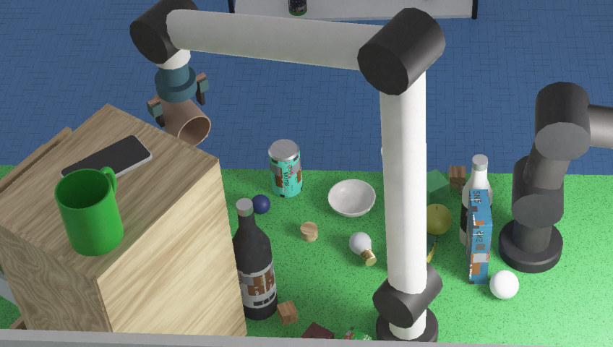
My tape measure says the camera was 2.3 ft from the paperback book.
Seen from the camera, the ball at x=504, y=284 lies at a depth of 7 ft.
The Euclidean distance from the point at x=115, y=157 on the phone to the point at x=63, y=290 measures 0.8 ft.
